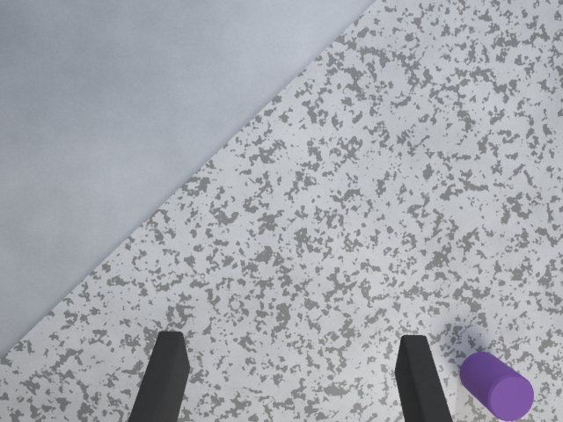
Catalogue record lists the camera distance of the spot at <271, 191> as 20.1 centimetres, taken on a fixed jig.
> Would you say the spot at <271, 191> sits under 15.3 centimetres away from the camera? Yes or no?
No.
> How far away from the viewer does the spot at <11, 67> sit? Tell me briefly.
That's 18.8 centimetres.
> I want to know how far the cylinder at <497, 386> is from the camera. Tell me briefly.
Depth: 19 centimetres.
